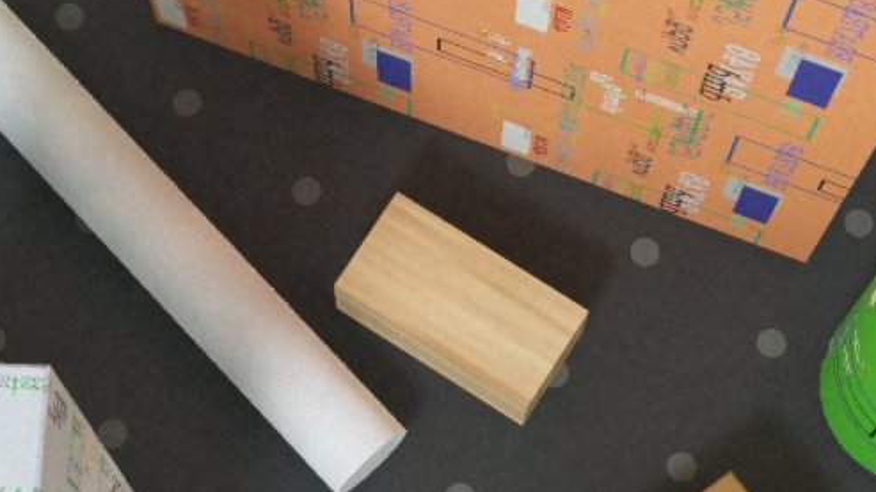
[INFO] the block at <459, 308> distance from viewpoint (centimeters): 67.1
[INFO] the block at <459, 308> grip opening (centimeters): 3.5
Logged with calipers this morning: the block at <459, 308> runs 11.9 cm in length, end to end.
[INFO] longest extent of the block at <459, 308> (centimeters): 11.9
